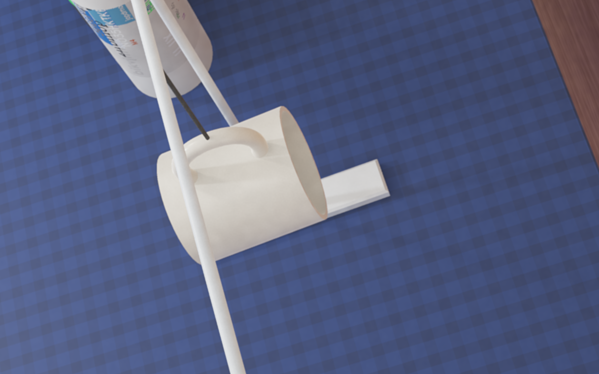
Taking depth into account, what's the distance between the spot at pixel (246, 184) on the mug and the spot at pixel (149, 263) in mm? 298 mm.
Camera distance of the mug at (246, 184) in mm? 675 mm.
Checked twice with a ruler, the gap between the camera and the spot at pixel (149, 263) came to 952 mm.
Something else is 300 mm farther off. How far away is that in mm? 1252 mm.
